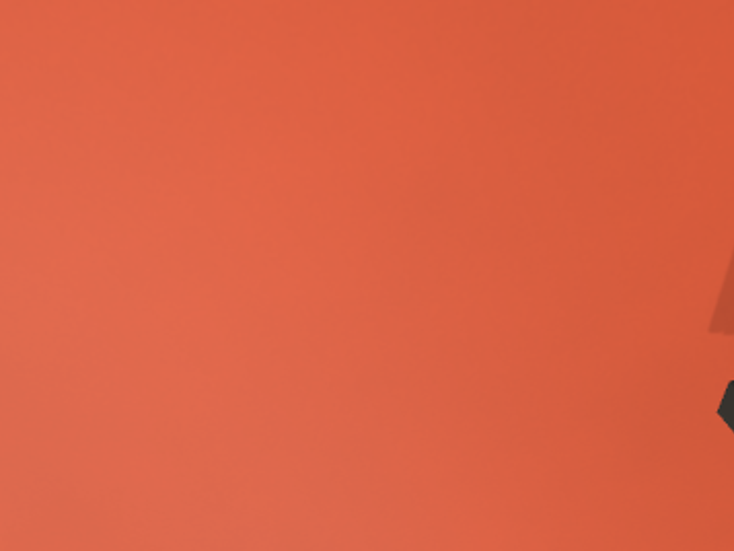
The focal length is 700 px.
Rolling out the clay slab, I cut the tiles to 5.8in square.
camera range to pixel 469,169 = 3.4in
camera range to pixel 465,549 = 4.6in
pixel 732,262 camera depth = 3.8in
